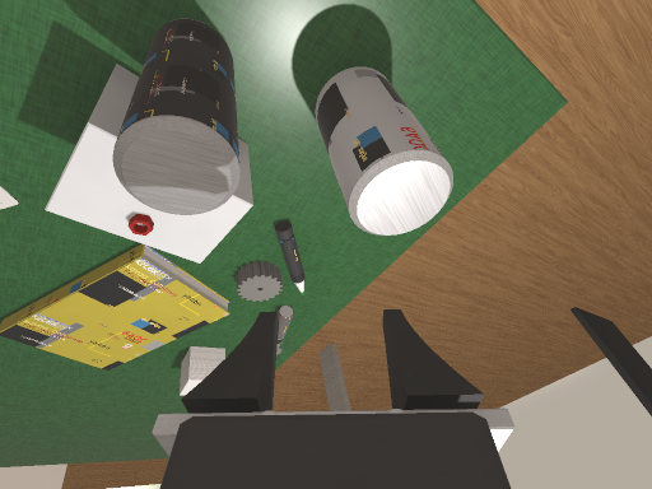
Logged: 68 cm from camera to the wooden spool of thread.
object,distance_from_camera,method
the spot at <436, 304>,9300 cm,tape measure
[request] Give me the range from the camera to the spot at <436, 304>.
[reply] 9300 cm can't be right. It looks like about 214.2 cm.
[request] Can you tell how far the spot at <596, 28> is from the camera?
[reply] Approximately 106.5 cm.
